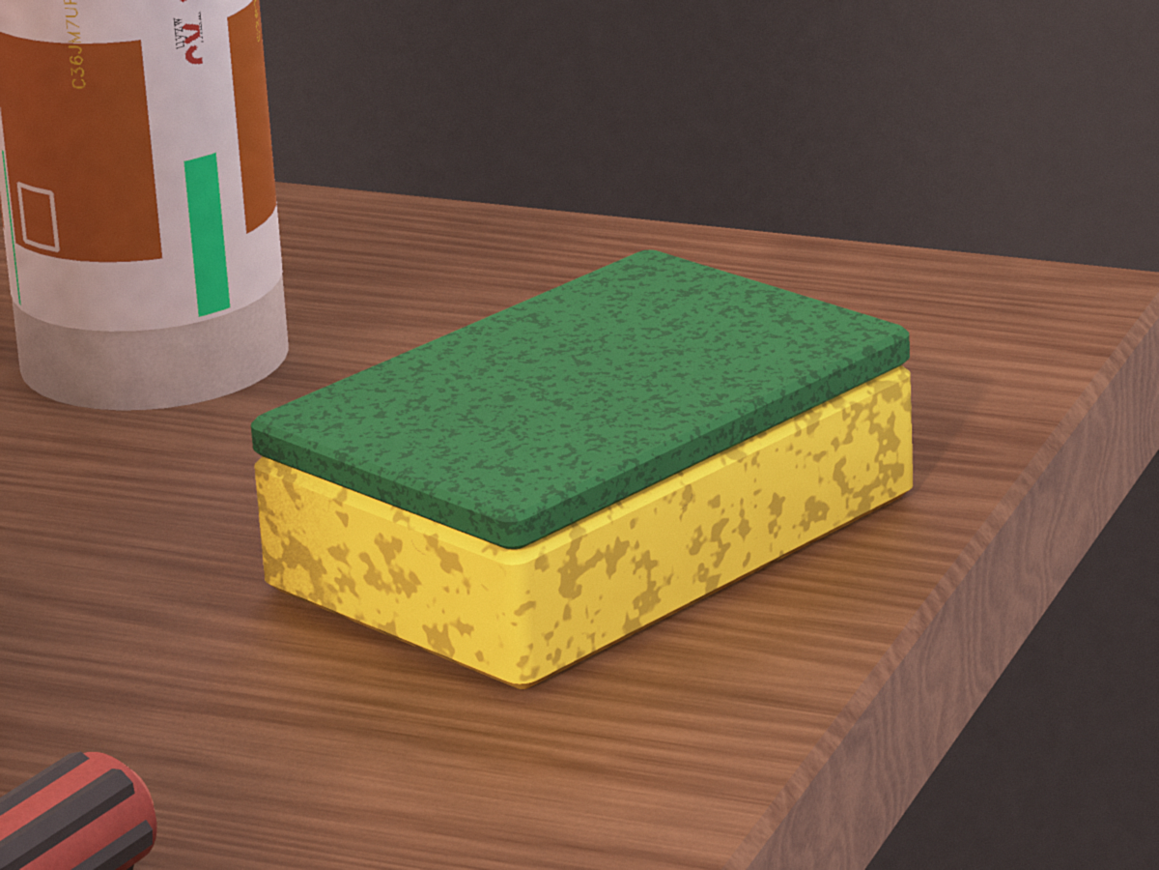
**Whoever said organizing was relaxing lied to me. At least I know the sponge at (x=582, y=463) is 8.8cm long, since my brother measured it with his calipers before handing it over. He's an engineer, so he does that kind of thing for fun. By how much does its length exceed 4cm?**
4.8cm

